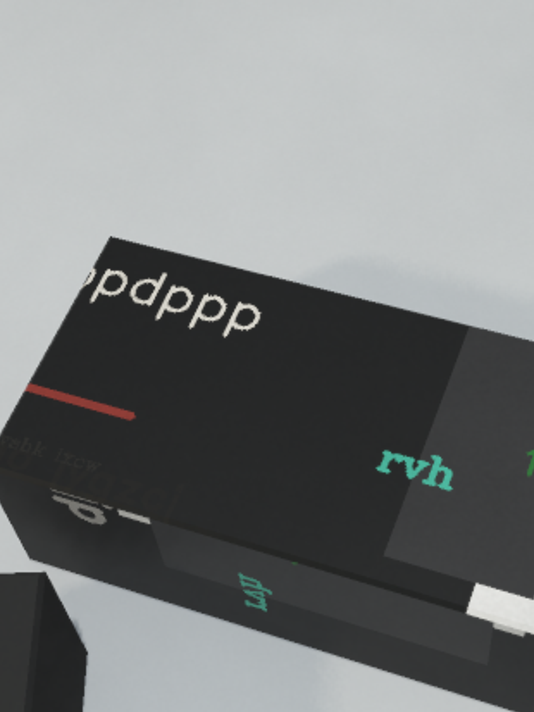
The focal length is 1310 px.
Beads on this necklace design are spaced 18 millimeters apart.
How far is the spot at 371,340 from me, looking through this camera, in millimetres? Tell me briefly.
That's 231 millimeters.
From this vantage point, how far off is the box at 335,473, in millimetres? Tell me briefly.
215 millimeters from the camera.
